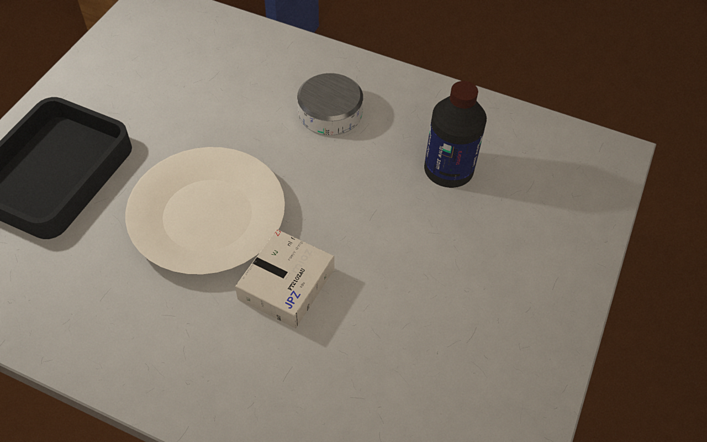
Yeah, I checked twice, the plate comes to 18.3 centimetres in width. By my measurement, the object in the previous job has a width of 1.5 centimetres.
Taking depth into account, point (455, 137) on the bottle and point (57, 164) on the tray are 48.7 centimetres apart.
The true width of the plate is 18.3 centimetres.
